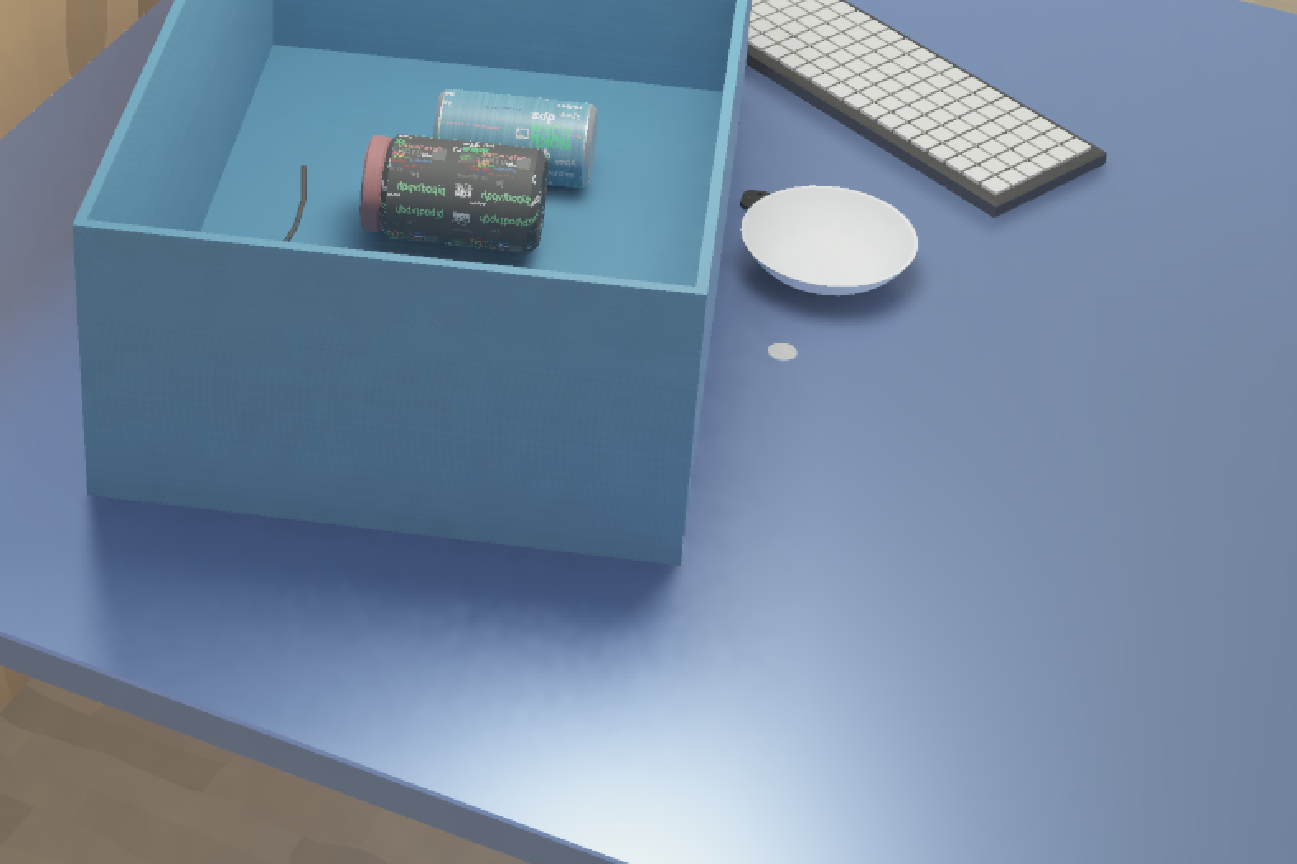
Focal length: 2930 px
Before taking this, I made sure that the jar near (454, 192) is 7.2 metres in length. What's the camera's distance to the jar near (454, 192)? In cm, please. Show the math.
7.2 metres can't be right, so I'll go by the picture.
Actual size: about 13.7 cm
Opposite edges: (361, 182), (544, 202)
Apparent size = sqrt((544 - 361)^2 + (202 - 182)^2) = 184 px
Depth = focal length * actual size / apparent size = 2930 * 13.7 / 184 = 218.2 cm
